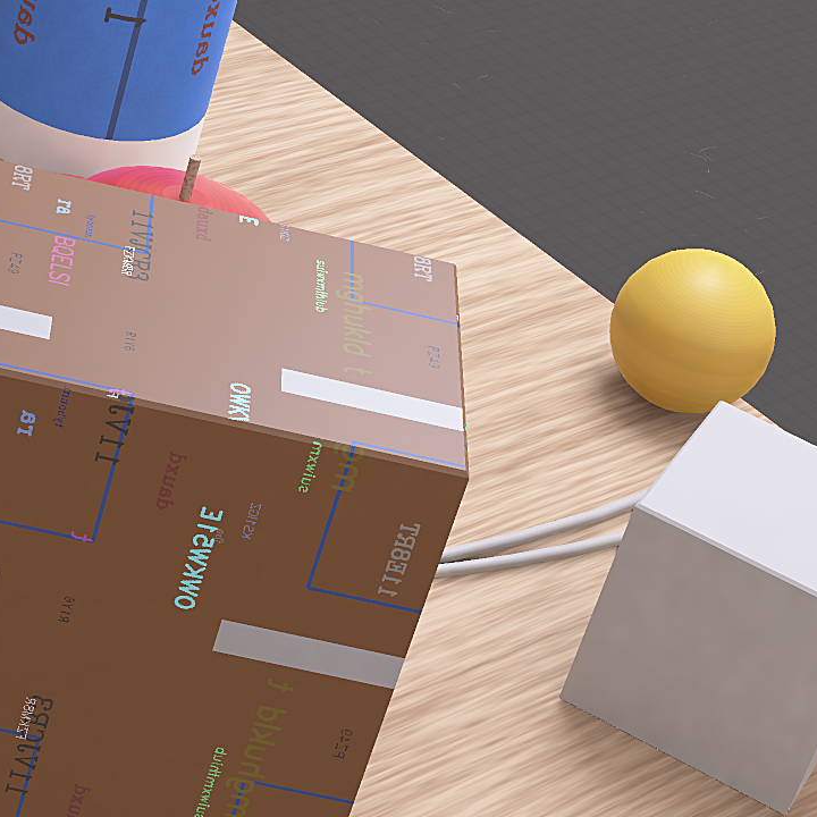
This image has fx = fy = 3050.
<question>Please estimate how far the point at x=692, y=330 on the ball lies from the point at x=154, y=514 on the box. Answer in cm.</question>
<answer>28.3cm</answer>
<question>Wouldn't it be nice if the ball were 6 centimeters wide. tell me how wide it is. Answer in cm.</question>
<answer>4cm</answer>
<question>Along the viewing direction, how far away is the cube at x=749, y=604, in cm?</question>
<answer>62.5cm</answer>
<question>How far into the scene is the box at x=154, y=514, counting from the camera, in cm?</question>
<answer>48.8cm</answer>
